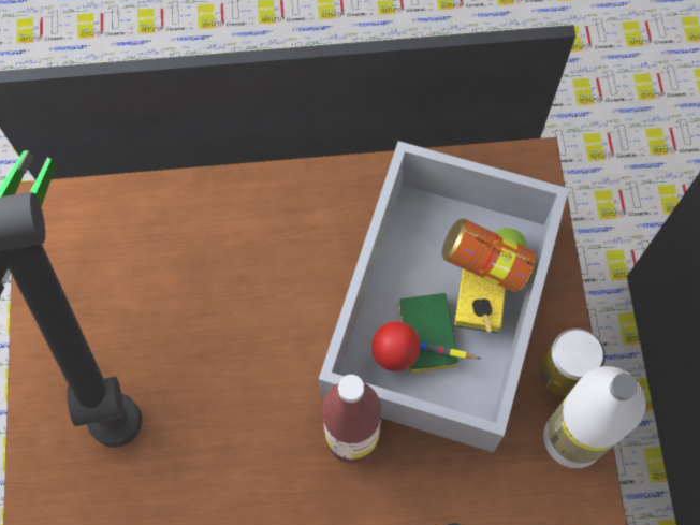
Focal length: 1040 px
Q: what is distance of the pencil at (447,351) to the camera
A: It's about 1.52 metres away.
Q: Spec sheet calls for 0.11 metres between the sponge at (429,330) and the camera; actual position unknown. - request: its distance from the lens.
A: Roughly 1.55 metres.
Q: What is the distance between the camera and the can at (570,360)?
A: It's about 1.44 metres away.
